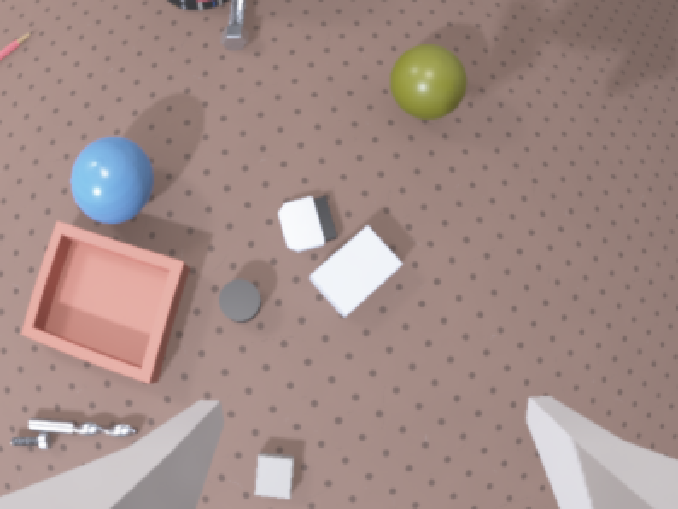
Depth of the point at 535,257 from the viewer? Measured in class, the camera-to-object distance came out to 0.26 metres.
0.26 metres.

